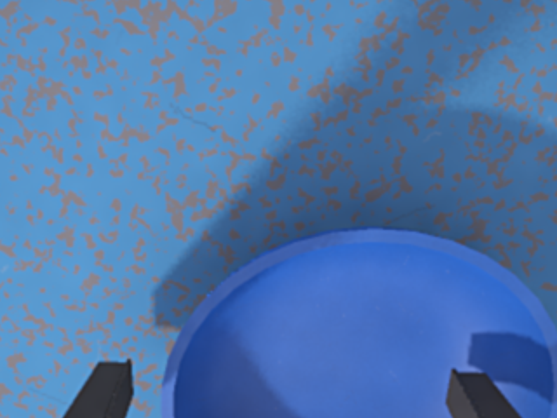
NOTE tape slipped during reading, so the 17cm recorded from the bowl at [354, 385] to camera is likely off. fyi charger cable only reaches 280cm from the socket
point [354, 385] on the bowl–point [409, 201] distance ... 5.7cm.
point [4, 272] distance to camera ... 14cm.
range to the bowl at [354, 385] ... 15.3cm.
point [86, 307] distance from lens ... 14.5cm.
